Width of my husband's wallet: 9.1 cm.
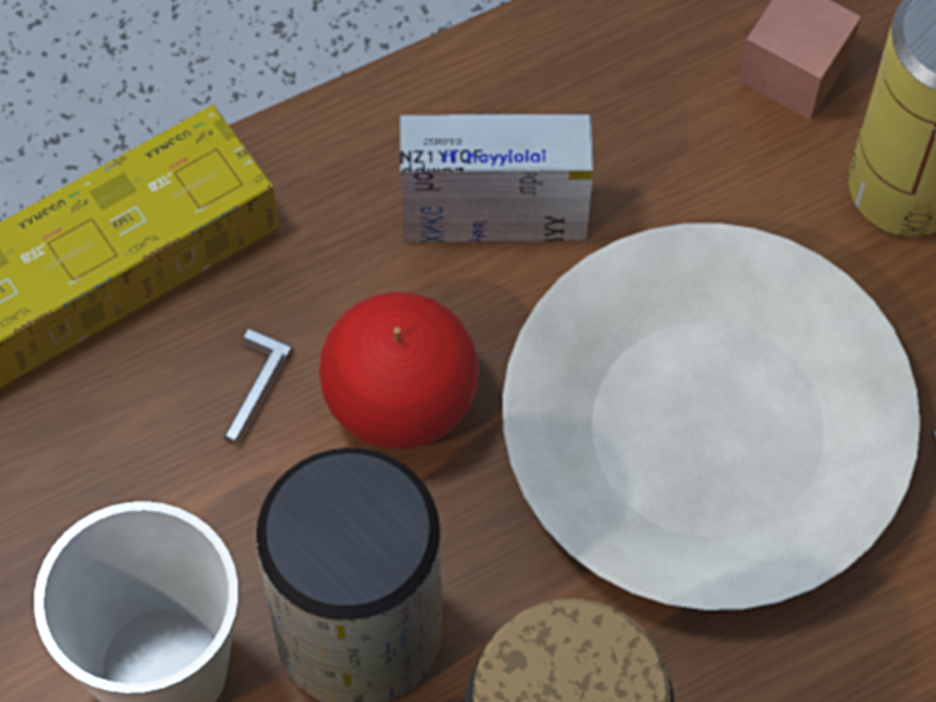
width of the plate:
17.2 cm
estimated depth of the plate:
109.3 cm
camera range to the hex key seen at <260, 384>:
107.8 cm
